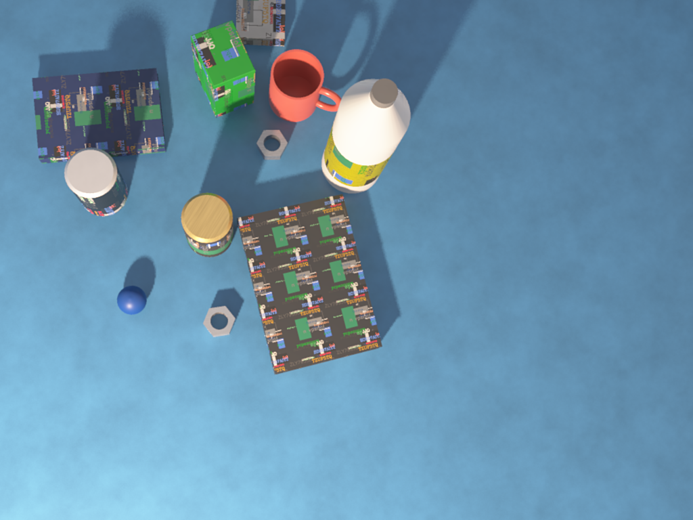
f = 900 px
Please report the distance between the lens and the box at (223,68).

About 119 centimeters.

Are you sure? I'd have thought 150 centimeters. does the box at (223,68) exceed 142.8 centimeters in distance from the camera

No.

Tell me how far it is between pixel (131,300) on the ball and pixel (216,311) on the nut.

About 11.6 centimeters.

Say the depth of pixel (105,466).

About 121.7 centimeters.

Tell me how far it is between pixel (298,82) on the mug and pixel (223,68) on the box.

About 16.9 centimeters.

